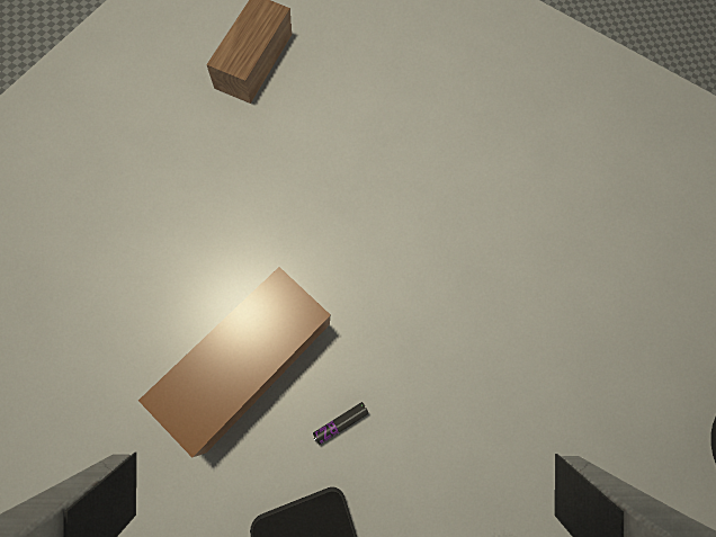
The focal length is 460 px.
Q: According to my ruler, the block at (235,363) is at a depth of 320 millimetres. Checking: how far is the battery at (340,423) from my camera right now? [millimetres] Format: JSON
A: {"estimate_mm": 342}
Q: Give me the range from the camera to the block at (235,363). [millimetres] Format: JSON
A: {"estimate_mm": 320}
